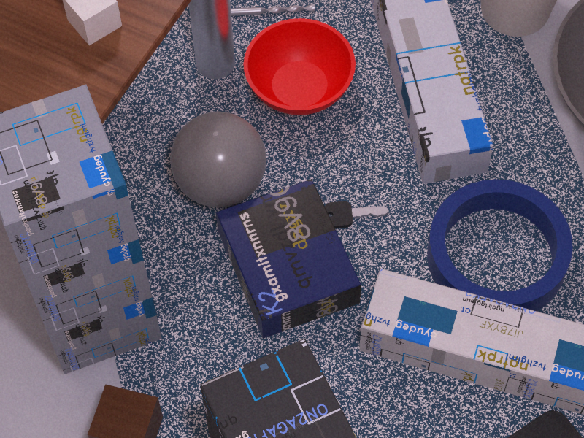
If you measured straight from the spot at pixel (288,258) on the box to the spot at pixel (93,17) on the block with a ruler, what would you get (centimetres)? Going straight from the spot at pixel (288,258) on the box to the spot at pixel (93,17) on the block covers 20.7cm.
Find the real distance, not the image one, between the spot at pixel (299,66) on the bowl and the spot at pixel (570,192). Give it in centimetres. As the crow flies, the spot at pixel (299,66) on the bowl to the spot at pixel (570,192) is 22.1cm.
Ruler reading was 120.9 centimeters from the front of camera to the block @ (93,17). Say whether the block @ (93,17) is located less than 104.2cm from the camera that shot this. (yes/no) no
